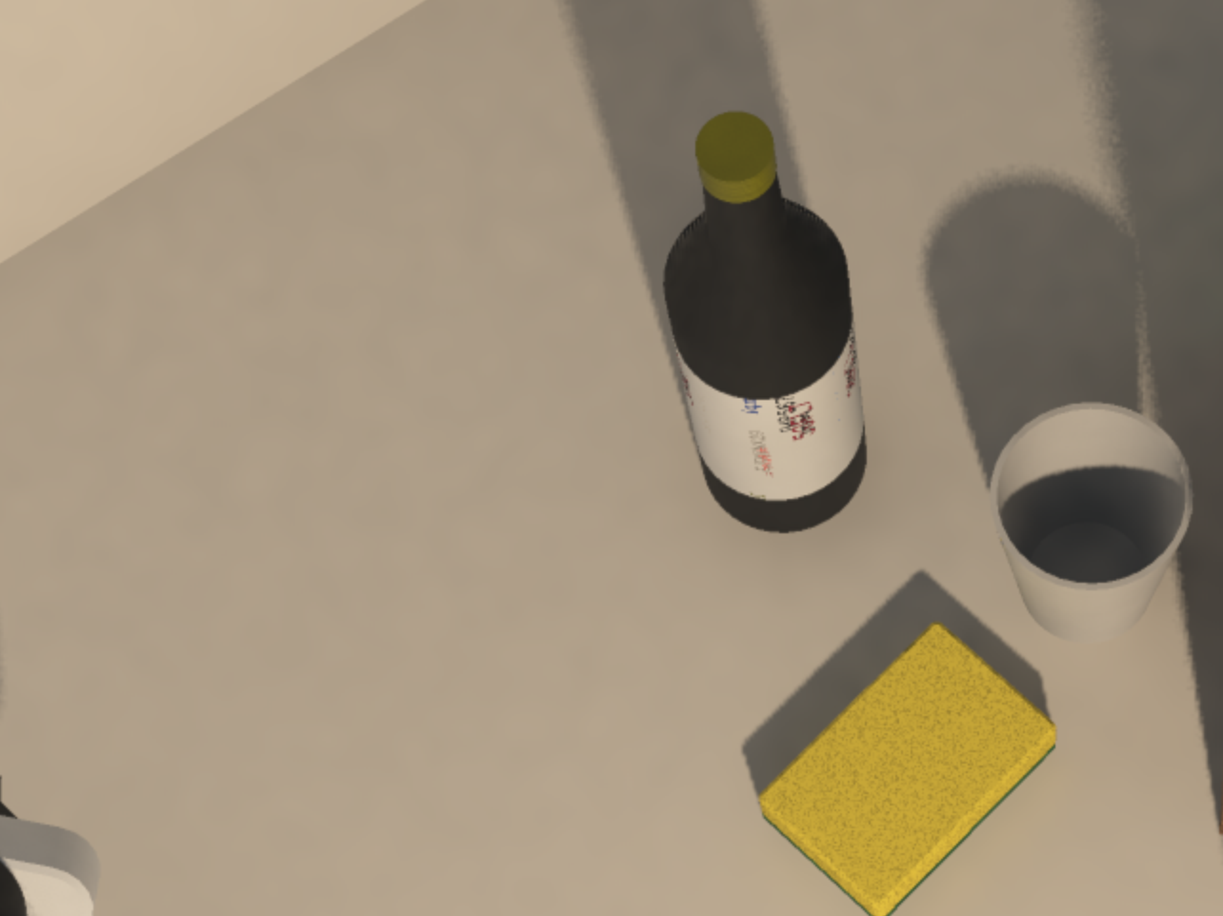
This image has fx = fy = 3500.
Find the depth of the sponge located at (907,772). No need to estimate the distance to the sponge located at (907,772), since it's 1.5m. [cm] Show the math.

Depth: about 150.0 cm (from the question)
So the depth is 150.0 cm.
